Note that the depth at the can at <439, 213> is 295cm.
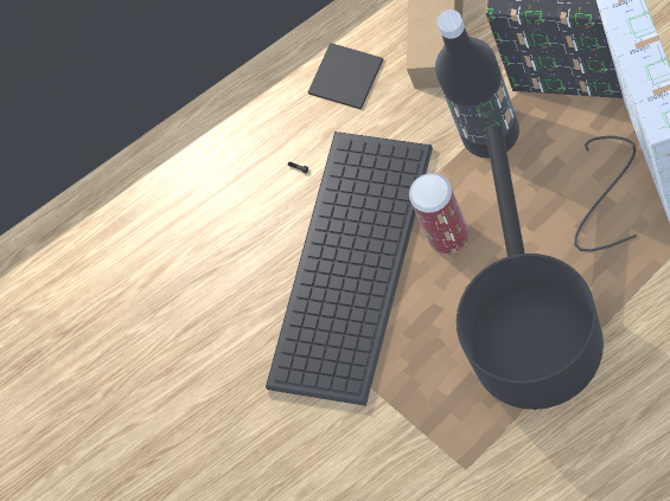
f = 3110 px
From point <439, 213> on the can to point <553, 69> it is 20cm.
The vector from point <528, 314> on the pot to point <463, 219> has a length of 11cm.
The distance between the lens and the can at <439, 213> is 295cm.
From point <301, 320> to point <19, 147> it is 44cm.
